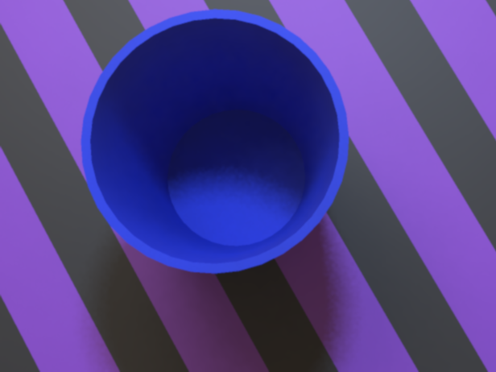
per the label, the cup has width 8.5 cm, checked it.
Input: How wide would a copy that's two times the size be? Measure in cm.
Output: 17 cm
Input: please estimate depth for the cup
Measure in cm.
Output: 45.4 cm
